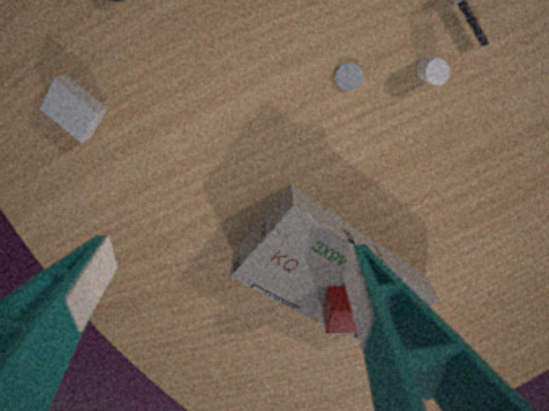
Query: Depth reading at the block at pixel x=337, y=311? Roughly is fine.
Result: It's roughly 24cm from the lens.
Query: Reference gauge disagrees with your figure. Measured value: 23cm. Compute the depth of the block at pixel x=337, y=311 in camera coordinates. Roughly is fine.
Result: I'll go with the given 23cm.
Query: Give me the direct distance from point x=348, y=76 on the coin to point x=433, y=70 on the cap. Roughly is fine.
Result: Straight line: 6cm.
